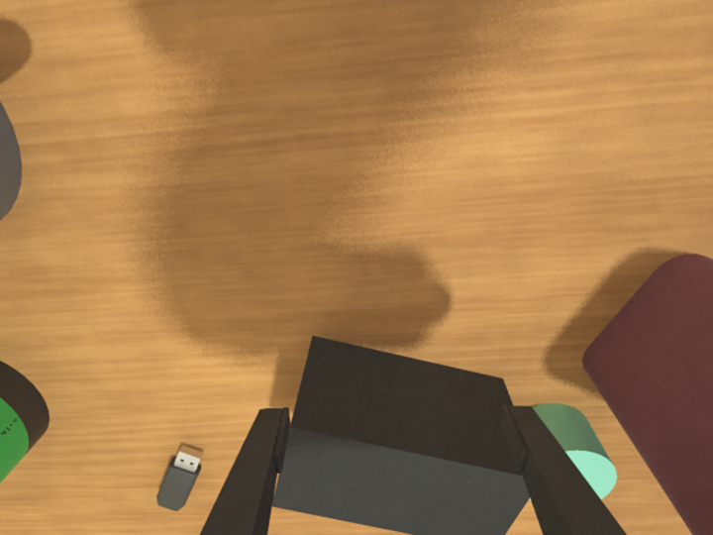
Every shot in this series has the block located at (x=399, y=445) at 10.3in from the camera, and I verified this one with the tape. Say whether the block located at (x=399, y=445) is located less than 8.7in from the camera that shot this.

Nope

